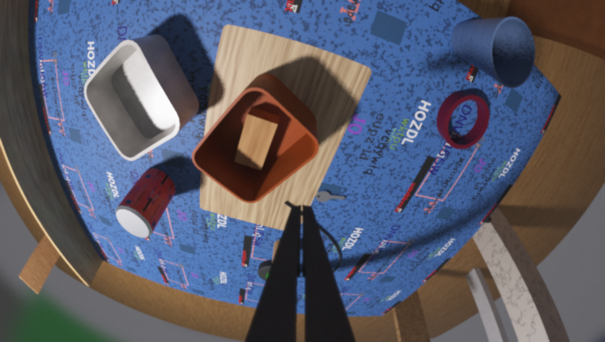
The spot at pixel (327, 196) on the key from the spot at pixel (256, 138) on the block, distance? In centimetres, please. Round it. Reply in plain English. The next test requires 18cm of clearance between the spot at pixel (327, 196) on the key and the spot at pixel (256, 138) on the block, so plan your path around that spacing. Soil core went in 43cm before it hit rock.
The Euclidean distance from the spot at pixel (327, 196) on the key to the spot at pixel (256, 138) on the block measures 16cm.

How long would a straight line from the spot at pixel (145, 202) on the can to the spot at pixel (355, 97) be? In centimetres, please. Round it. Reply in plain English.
Between the spot at pixel (145, 202) on the can and the spot at pixel (355, 97), the distance is 35cm.

